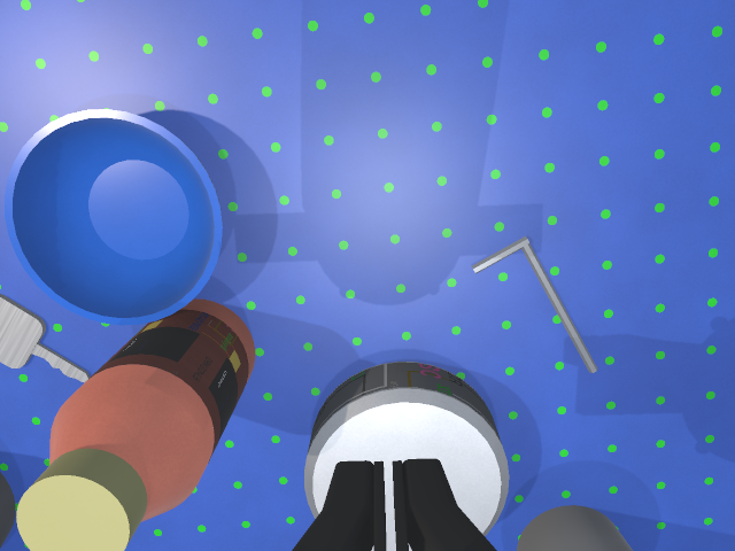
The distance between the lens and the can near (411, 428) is 25 centimeters.
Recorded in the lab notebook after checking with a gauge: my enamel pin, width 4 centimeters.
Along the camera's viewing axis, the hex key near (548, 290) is 27 centimeters out.
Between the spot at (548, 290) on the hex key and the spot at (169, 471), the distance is 17 centimeters.
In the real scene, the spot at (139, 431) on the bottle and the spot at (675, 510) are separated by 25 centimeters, point to point.
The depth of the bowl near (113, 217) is 26 centimeters.
